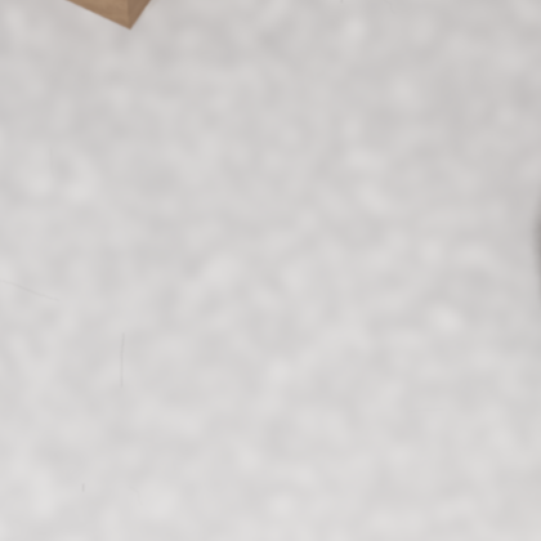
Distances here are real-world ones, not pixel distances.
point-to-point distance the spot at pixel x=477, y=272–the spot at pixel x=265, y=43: 15.6 centimeters.
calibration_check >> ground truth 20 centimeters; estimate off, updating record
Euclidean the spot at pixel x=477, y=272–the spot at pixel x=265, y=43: 20 centimeters.
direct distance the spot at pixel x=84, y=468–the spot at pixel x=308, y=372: 13.6 centimeters.
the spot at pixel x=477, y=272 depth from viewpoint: 119.2 centimeters.
